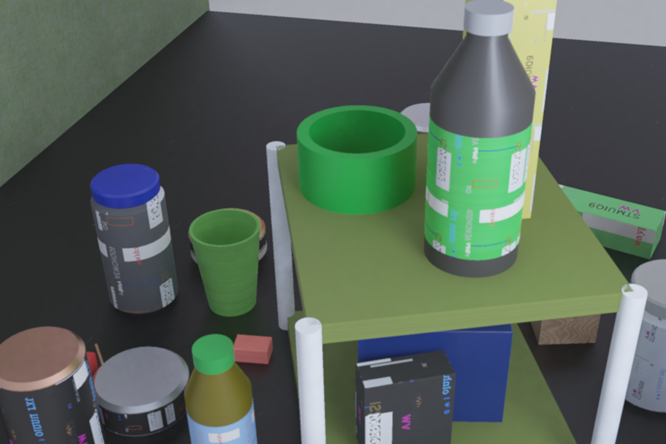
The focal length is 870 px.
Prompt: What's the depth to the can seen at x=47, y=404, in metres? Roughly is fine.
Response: Estimated at 0.67 m.

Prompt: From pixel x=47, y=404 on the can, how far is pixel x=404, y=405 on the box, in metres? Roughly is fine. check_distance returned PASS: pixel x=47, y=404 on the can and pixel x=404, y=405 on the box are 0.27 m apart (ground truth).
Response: Using the given value, 0.27 m.

